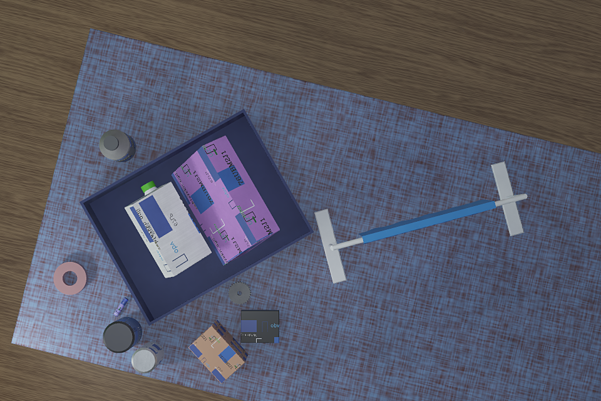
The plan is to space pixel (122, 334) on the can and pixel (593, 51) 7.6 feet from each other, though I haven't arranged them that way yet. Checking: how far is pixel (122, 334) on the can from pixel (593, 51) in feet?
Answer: About 5.9 feet apart.
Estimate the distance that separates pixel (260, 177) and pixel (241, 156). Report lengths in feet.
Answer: It comes to 0.2 feet.
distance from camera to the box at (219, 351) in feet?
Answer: Depth: 7.7 feet.
